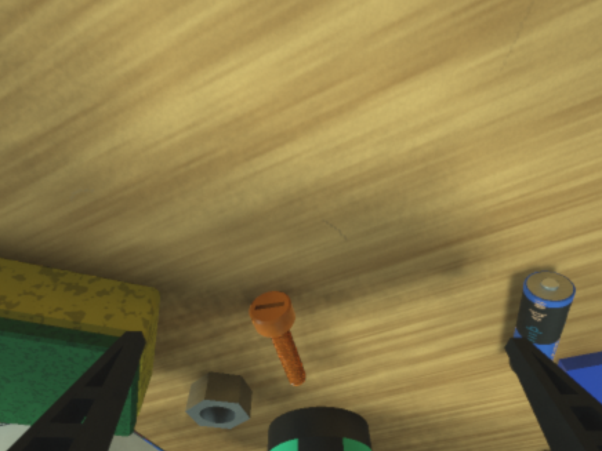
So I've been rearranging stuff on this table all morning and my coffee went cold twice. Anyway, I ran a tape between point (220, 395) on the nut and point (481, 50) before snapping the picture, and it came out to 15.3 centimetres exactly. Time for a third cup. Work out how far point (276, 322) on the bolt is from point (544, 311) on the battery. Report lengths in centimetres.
8.9 centimetres.
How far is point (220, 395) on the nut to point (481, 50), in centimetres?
15.3 centimetres.
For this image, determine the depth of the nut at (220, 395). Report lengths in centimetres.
15.2 centimetres.
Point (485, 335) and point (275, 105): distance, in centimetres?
12.6 centimetres.
